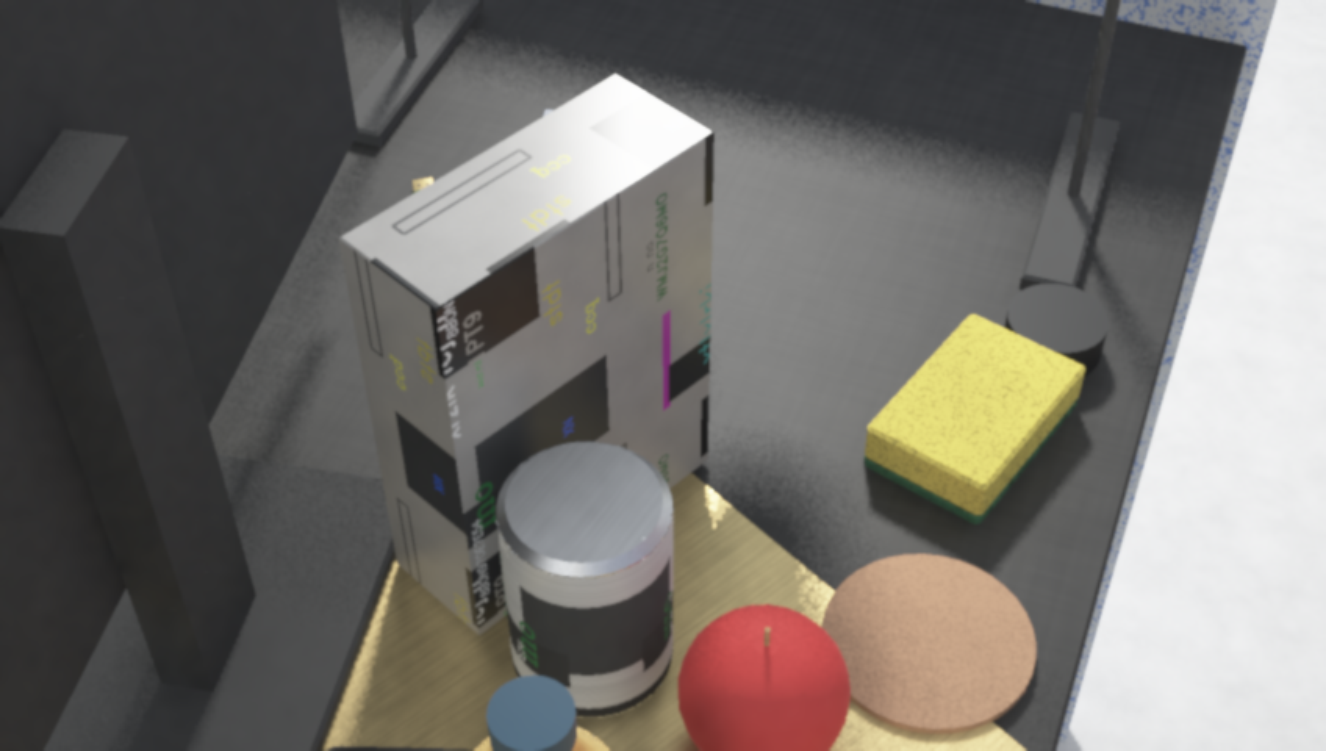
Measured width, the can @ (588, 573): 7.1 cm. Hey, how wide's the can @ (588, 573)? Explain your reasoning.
Real size = 7.1 cm (your figure)
So the width is 7.1 cm.
